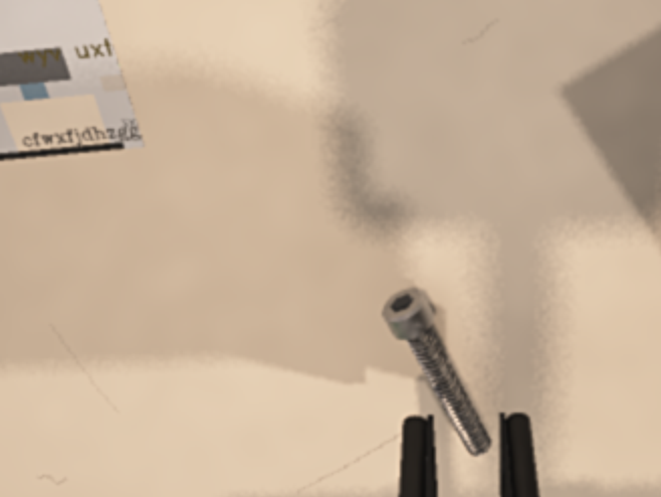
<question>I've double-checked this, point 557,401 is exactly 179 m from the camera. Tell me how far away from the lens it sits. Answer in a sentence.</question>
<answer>I think there's been a mix-up: it looks like 179mm, not 179 m.</answer>
